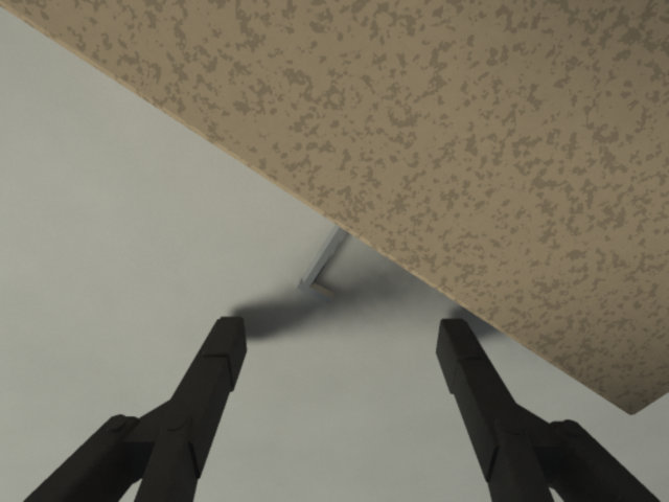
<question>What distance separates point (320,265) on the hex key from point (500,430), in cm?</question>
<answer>7.1 cm</answer>
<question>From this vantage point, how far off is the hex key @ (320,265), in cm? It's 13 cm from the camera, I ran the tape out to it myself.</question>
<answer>13 cm</answer>
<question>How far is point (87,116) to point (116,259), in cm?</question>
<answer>4.9 cm</answer>
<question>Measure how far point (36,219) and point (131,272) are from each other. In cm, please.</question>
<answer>3.5 cm</answer>
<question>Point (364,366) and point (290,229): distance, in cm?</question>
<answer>6.8 cm</answer>
